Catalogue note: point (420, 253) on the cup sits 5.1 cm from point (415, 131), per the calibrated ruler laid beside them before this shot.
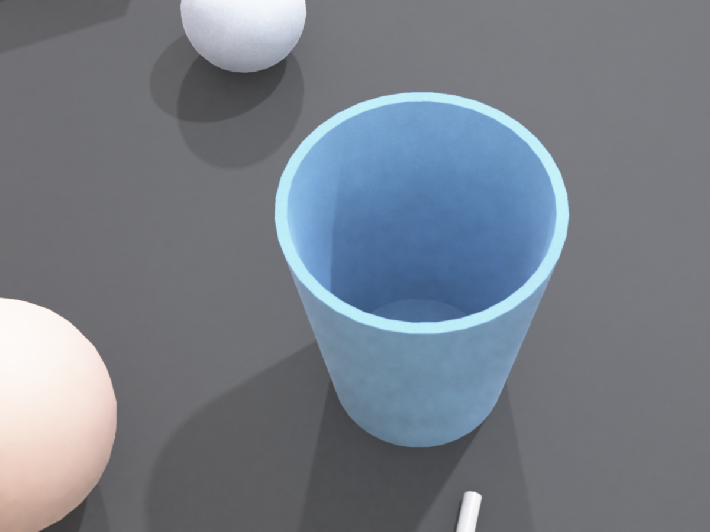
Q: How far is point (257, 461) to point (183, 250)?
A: 7.9 cm
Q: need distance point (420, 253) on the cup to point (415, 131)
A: 5.1 cm
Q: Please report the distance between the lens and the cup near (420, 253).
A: 42.2 cm
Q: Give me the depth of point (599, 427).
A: 41.8 cm
